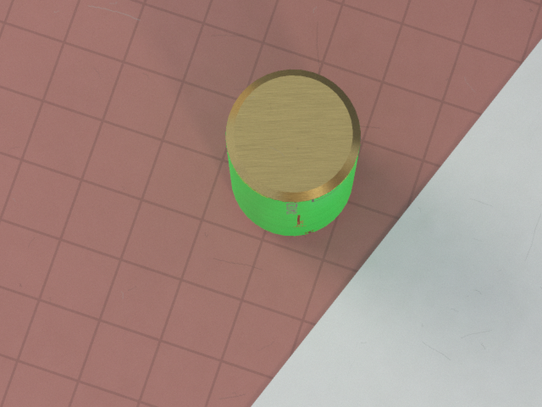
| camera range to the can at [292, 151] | 106.5 centimeters |
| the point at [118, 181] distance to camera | 118.7 centimeters |
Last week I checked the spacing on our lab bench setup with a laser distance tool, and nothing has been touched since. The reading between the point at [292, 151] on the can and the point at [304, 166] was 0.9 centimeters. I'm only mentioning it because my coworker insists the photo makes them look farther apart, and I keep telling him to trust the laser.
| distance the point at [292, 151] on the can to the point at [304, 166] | 0.9 centimeters |
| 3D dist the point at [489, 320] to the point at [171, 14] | 22.9 centimeters |
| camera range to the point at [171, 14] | 114.2 centimeters |
